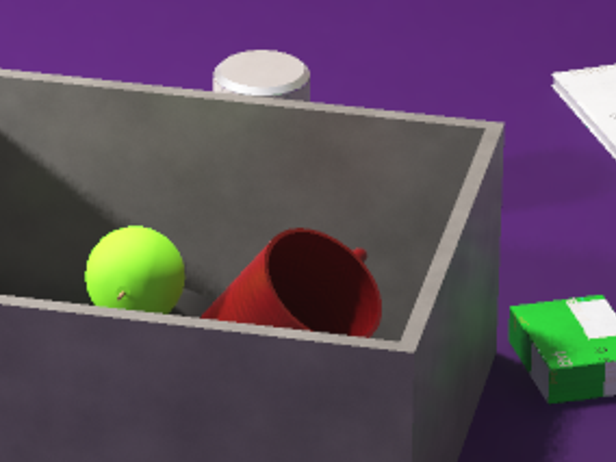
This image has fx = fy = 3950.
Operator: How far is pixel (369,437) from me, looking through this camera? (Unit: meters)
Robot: It's 2.31 meters away.
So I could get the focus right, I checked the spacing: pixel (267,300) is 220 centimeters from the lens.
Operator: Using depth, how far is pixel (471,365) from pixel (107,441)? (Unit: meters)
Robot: 0.25 meters
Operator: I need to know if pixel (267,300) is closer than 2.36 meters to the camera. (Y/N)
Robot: Y
